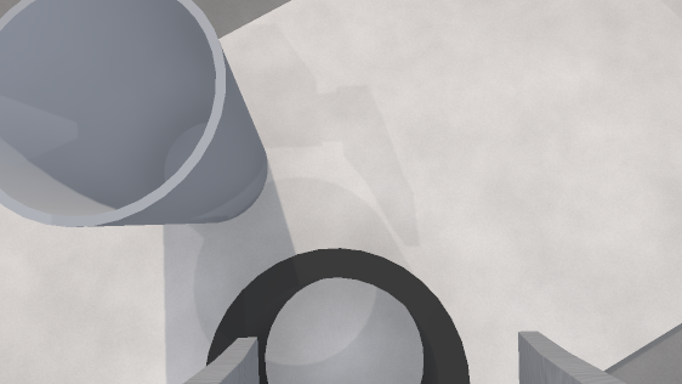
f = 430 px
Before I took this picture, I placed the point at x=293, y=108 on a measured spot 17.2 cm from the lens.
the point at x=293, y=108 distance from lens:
17.2 cm
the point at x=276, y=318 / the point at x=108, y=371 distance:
6.4 cm
